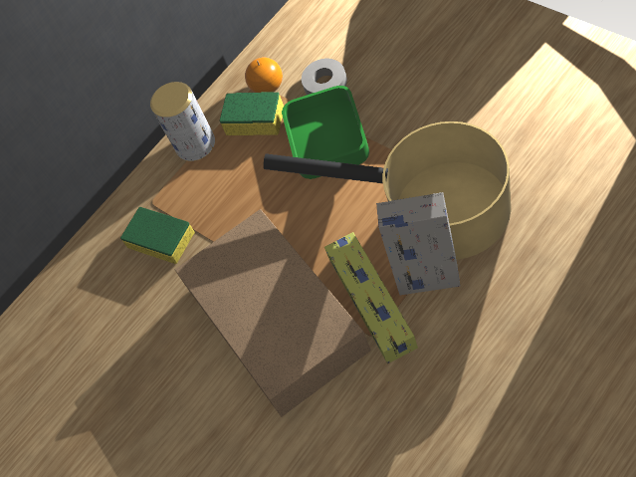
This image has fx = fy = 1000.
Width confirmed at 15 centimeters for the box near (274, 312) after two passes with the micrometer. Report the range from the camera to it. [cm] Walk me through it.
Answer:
Actual size ≈ 15.0 cm (your figure)
Endpoints: (228, 343), (318, 277)
Size in pixels = sqrt((318 - 228)^2 + (343 - 277)^2) = 112 px
Distance from the camera = focal length * actual size / size in pixels = 1000 * 15.0 / 112 = 133.9 cm
